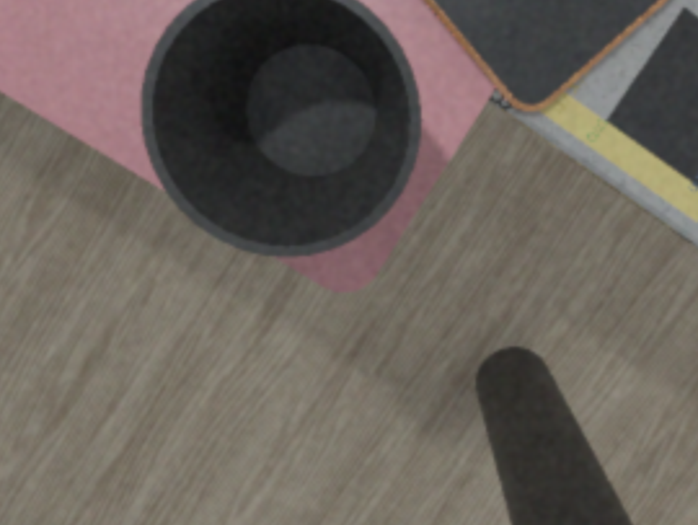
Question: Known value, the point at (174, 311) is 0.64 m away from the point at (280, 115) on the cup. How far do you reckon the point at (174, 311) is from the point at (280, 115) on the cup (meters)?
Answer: 0.64 m

